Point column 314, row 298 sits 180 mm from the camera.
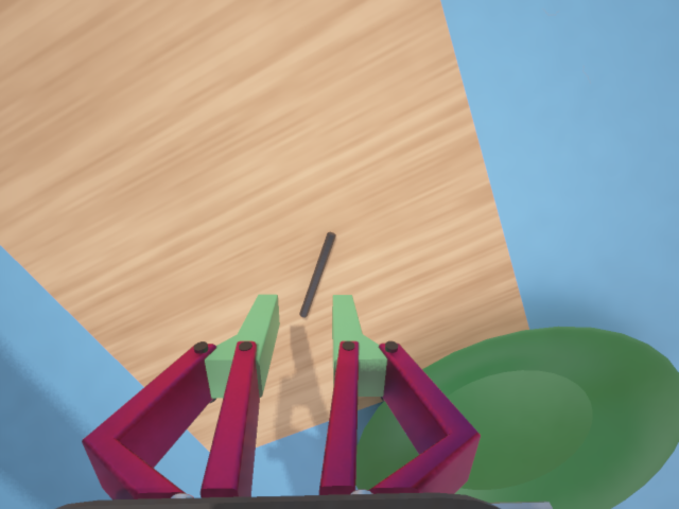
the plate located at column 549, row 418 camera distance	223 mm
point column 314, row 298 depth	180 mm
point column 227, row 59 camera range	131 mm
